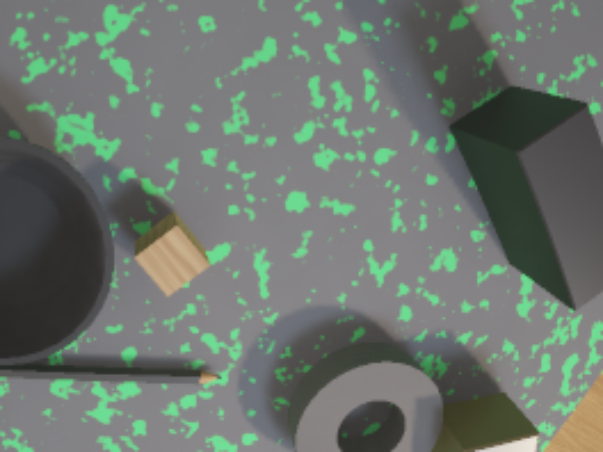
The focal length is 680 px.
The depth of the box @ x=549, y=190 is 0.231 m.
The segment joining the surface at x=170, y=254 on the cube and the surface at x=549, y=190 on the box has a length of 0.138 m.
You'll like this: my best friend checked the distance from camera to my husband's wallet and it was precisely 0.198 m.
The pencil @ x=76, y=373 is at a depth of 0.262 m.
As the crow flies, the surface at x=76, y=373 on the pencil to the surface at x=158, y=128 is 0.105 m.
